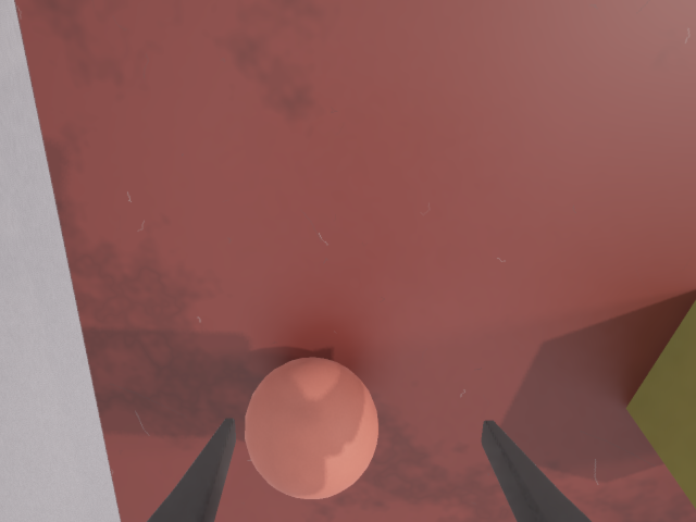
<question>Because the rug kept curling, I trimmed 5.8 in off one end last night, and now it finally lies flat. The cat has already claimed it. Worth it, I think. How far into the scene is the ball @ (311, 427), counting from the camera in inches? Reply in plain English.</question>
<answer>Somewhere near 6.9 in.</answer>
